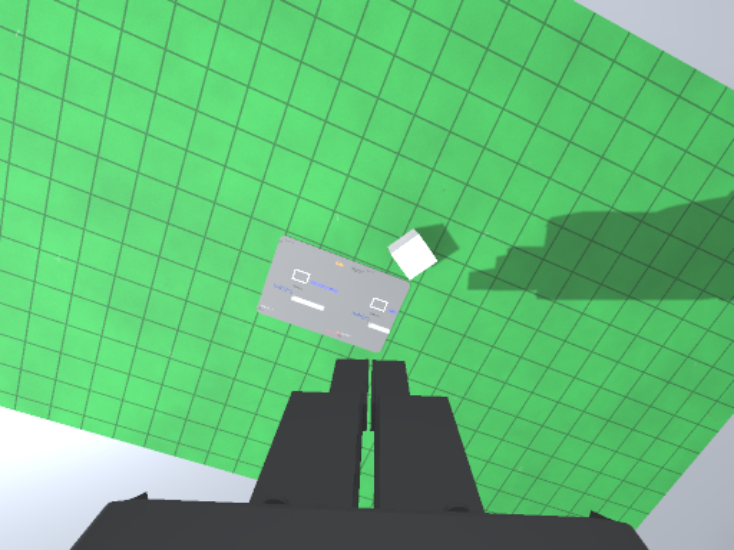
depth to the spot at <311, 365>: 9.3 inches
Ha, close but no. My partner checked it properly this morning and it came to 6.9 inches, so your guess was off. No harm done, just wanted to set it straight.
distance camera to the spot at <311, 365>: 6.9 inches
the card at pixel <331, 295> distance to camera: 6.5 inches
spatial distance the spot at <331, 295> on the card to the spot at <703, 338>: 7.5 inches
